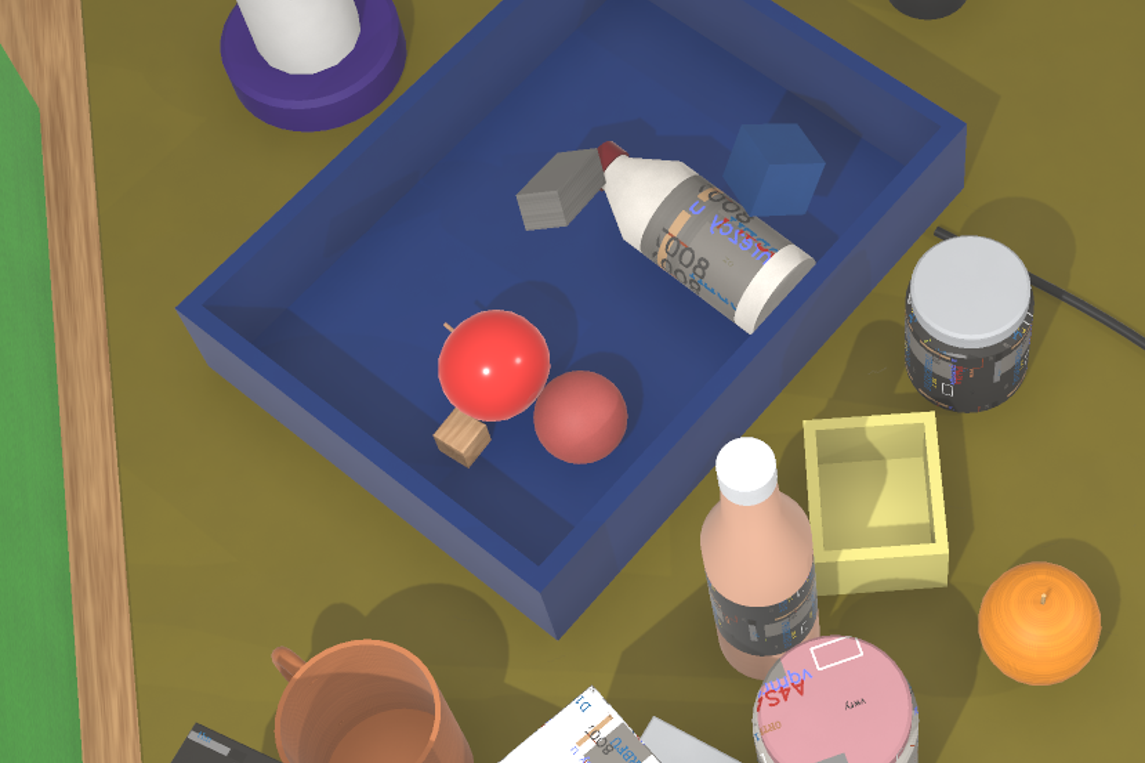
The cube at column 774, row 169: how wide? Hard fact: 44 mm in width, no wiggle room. 44 mm
